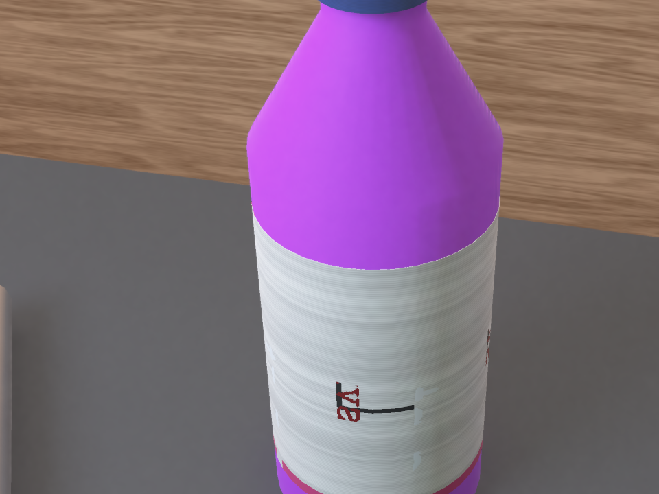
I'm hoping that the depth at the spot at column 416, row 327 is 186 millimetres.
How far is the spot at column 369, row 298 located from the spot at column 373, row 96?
53 millimetres
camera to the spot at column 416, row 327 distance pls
289 millimetres
